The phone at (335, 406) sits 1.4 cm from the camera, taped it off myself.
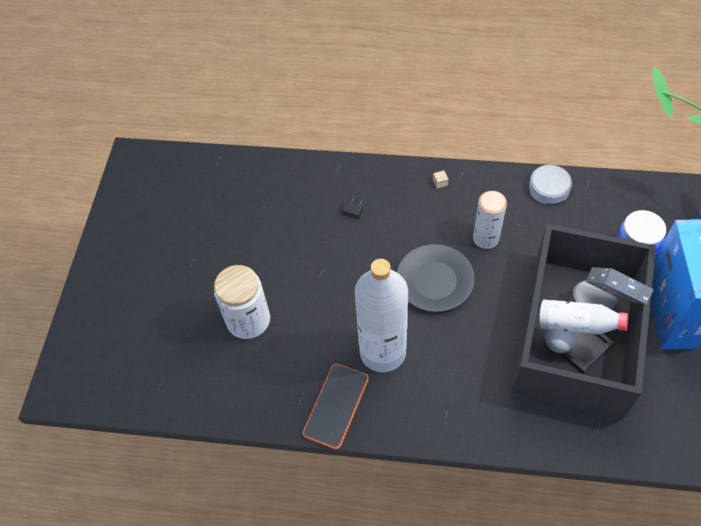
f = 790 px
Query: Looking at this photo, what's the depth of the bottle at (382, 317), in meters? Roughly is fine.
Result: 1.3m
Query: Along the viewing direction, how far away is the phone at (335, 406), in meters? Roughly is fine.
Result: I think there's been a mix-up: it looks like 1.4m, not 1.4 cm.
